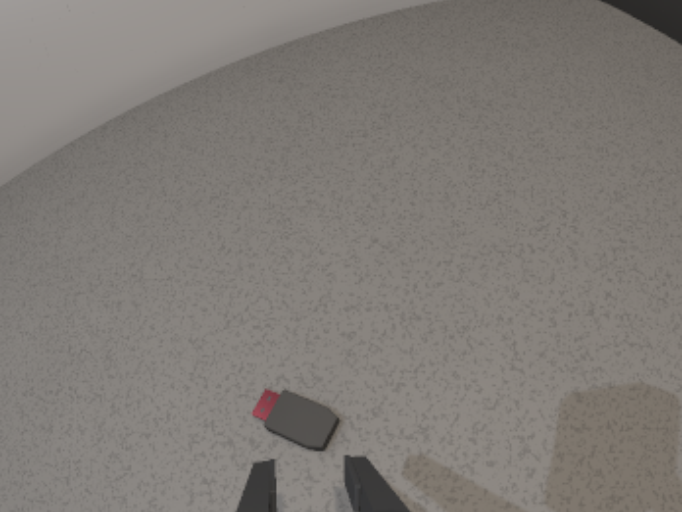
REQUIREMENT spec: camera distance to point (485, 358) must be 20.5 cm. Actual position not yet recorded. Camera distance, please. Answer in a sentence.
Relative to the camera, point (485, 358) sits at a depth of 19 cm.
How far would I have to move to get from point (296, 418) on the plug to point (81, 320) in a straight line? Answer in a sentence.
As the crow flies, point (296, 418) on the plug to point (81, 320) is 17.5 cm.
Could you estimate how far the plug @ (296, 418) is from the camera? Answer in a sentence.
The plug @ (296, 418) has a depth from the camera of 17.8 cm.
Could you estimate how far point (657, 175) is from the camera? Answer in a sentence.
The camera is separated from point (657, 175) by 24.4 cm.
